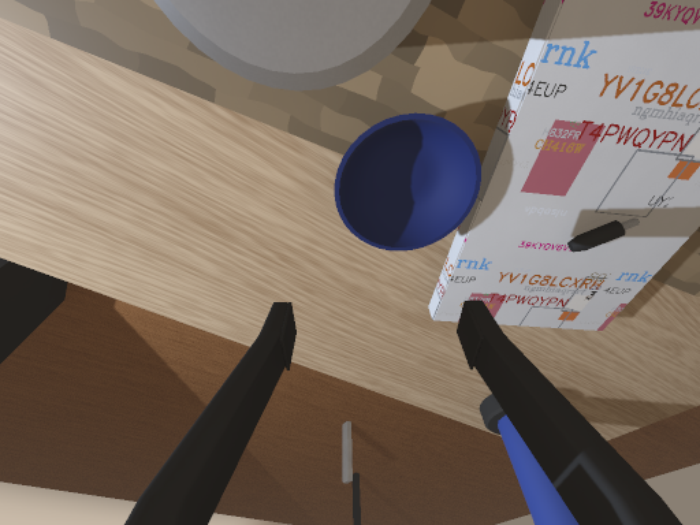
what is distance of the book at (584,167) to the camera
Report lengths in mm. Approx. 192 millimeters.
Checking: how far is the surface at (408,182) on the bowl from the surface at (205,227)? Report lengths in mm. Approx. 154 millimeters.
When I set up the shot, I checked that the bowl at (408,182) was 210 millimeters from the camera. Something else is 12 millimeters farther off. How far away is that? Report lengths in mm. 222 millimeters.
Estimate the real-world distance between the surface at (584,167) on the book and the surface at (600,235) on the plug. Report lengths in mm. Approx. 52 millimeters.
